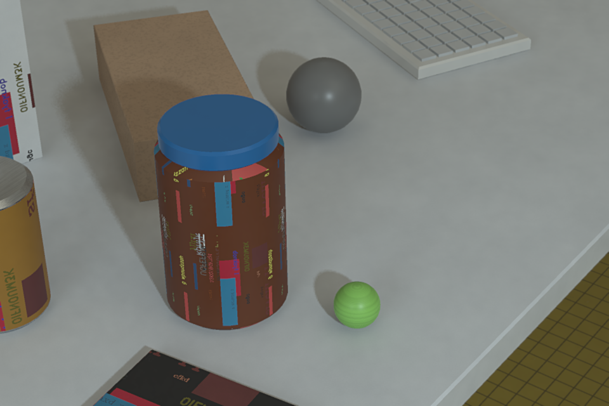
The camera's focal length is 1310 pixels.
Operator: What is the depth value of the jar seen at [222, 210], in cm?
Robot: 87.8
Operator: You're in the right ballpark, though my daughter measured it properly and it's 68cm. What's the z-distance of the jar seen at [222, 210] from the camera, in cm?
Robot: 68
